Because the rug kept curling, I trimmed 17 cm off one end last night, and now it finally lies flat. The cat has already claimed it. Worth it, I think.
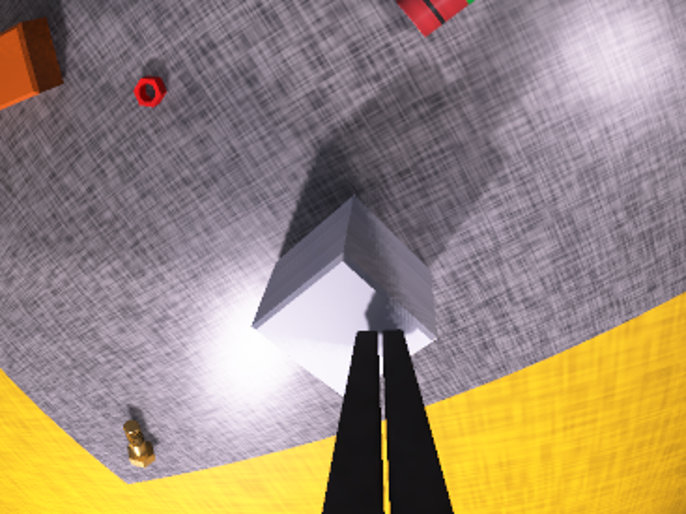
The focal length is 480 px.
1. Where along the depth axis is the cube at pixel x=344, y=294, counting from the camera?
14 cm
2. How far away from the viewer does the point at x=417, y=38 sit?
13 cm
